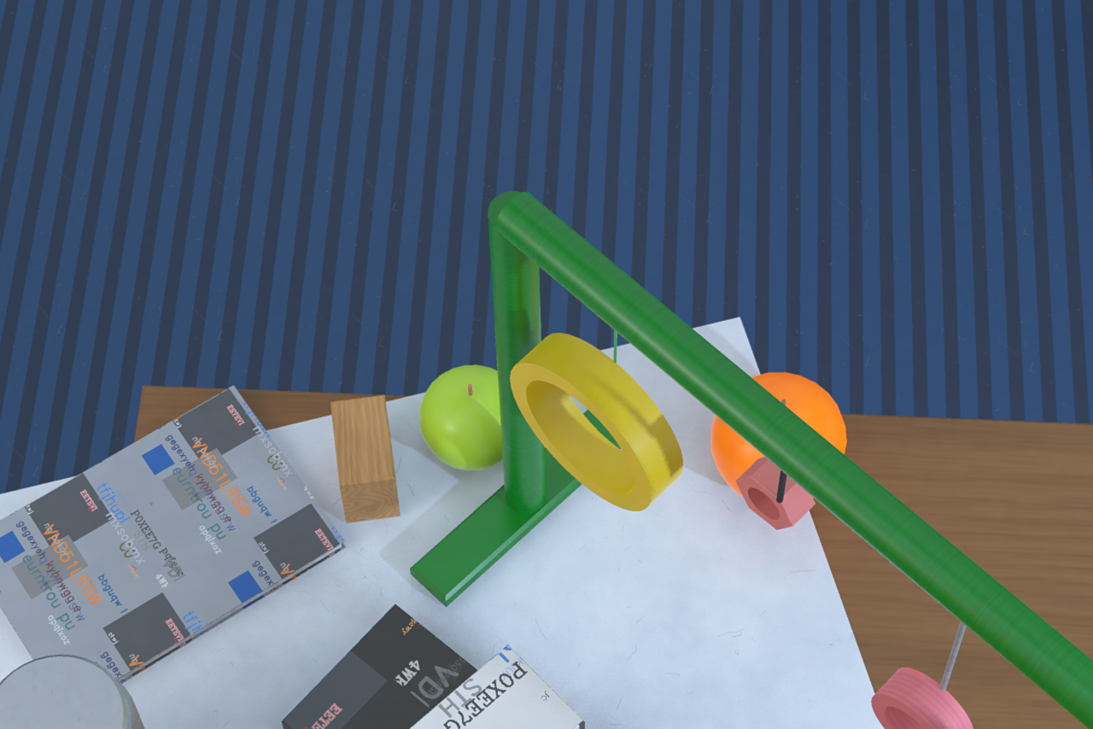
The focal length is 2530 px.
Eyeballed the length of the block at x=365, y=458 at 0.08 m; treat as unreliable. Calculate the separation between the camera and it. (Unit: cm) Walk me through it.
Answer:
True span ≈ 7.3 cm
Edge pixels: (357, 398), (372, 519)
Apparent span = √((372 - 357)² + (519 - 398)²) = 122 px
Distance = focal length · true span / apparent span = 2530 · 7.3 / 122 = 151.4 cm
